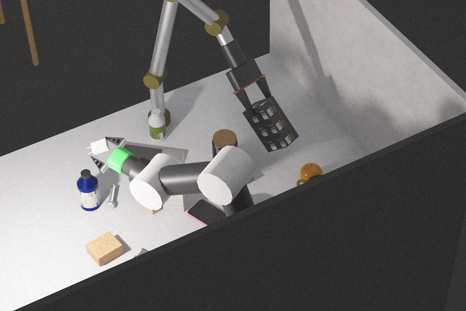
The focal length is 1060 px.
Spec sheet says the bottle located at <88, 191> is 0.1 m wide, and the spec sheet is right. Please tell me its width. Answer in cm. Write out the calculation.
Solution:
Real size ≈ 10.0 cm (as stated)
Answer: 10.0 cm
